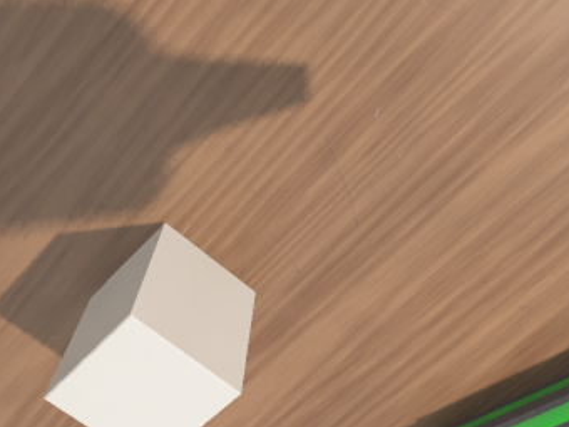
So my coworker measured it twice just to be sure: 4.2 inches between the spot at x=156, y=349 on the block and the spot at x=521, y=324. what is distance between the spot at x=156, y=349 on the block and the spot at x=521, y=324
4.2 inches
